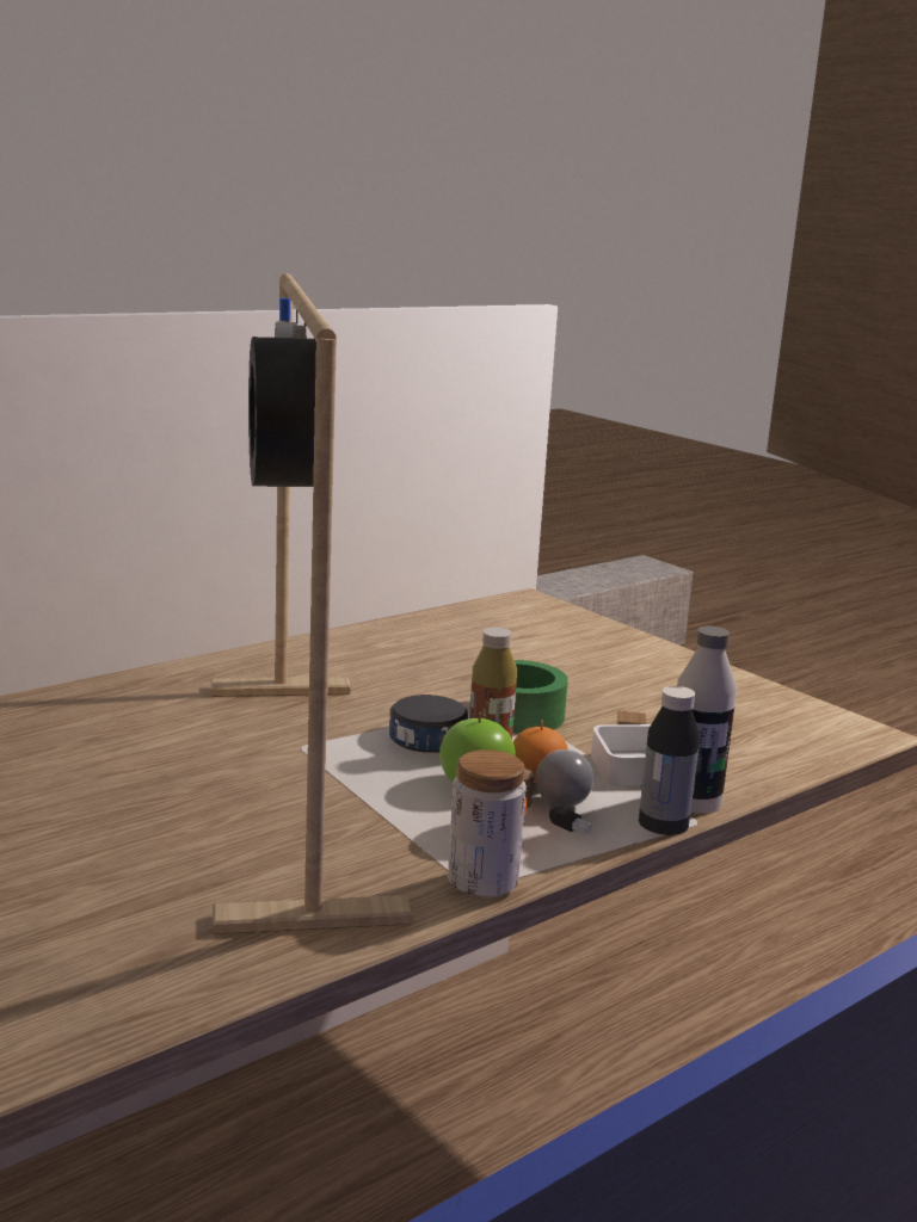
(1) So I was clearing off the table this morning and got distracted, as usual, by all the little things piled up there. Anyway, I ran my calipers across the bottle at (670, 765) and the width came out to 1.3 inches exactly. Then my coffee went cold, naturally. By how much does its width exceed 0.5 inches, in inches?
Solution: 0.8 inches.
